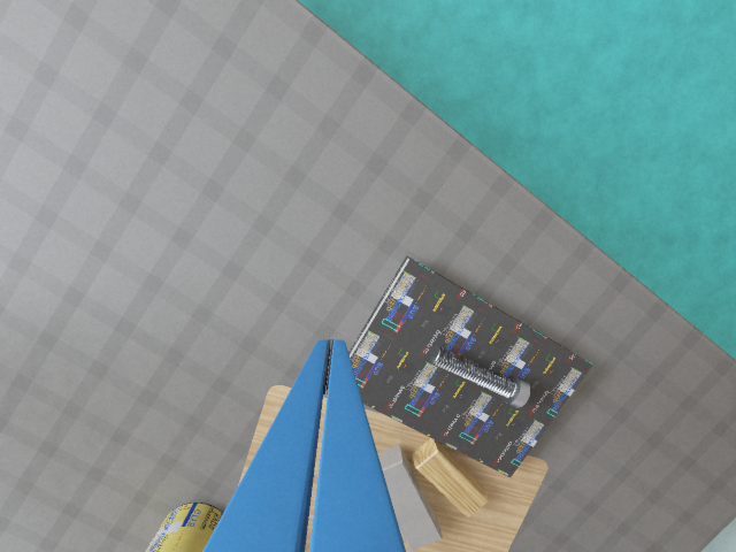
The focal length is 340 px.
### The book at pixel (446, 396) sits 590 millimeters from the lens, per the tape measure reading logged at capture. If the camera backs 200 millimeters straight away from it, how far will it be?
790 millimeters

